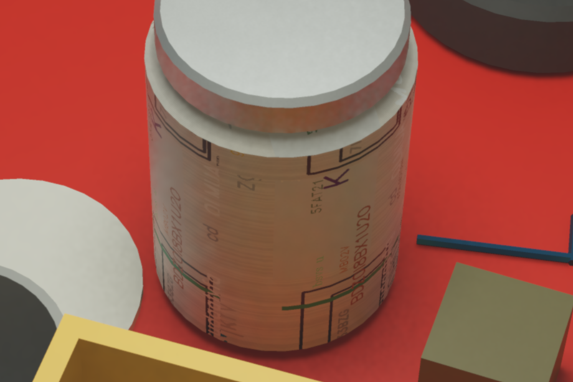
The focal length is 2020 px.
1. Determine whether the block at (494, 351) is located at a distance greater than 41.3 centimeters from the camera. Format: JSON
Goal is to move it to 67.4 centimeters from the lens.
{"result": true}
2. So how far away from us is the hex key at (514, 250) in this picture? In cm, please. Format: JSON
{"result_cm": 69.4}
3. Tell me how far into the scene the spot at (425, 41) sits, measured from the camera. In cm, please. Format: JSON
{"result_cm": 76}
